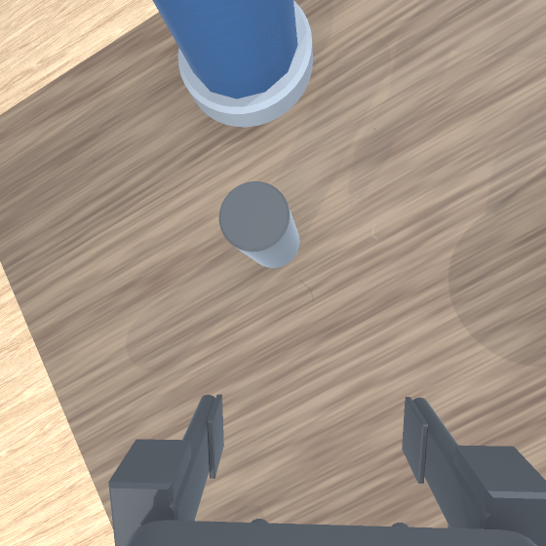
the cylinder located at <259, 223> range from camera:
16.8 centimeters.
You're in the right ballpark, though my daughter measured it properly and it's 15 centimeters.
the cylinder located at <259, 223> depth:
15 centimeters.
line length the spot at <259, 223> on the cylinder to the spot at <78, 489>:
90.6 centimeters.
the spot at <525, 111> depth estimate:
20 centimeters.
